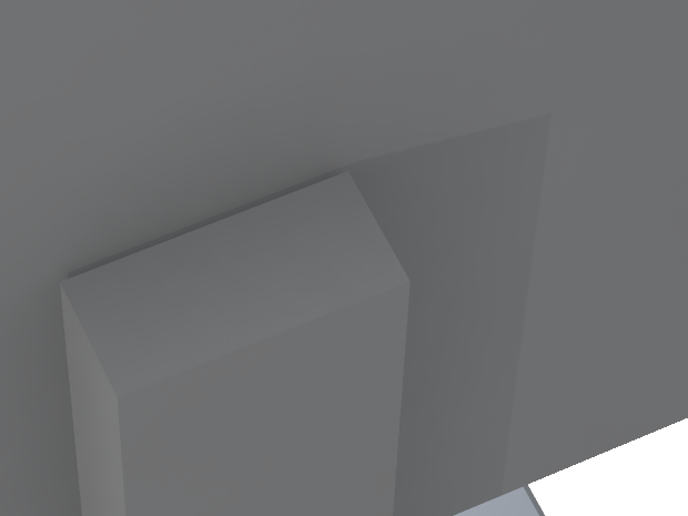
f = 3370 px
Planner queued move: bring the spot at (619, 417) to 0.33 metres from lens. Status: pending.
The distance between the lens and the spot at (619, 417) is 0.734 metres.
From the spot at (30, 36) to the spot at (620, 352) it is 0.223 metres.
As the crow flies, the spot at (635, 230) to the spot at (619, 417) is 0.08 metres.
